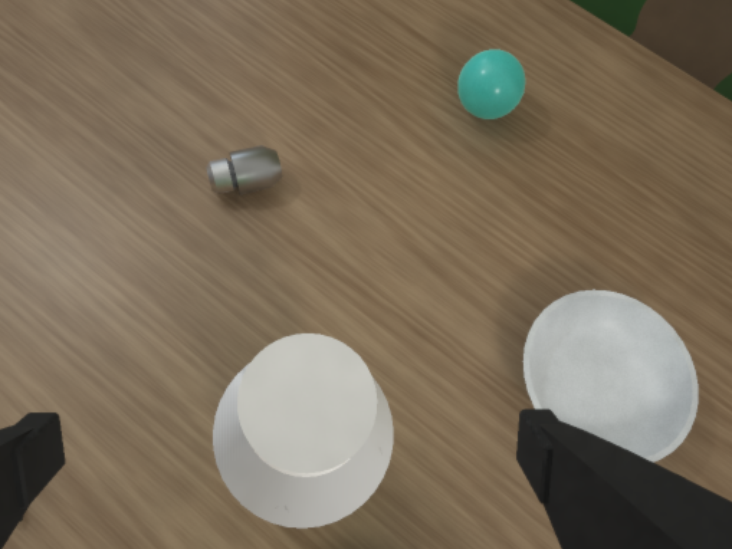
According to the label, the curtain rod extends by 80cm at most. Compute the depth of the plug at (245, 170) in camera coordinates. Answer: 30.8cm
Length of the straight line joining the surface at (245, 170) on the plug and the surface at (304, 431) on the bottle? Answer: 21.2cm
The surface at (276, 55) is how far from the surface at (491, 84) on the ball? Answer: 13.2cm
